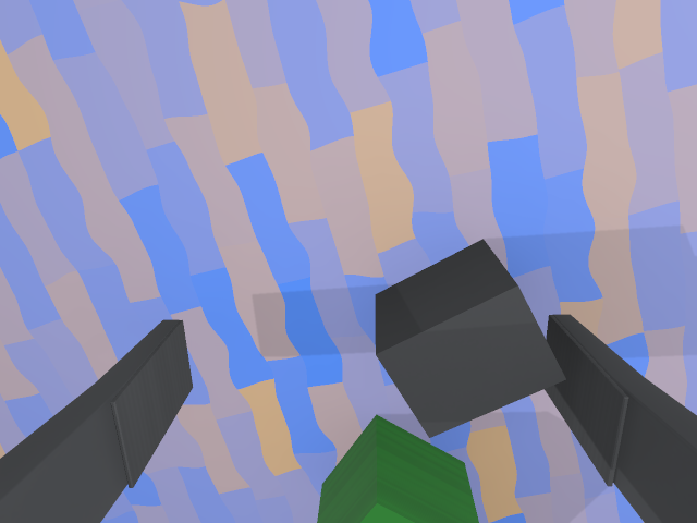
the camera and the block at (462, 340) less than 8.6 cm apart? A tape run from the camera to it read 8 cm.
yes
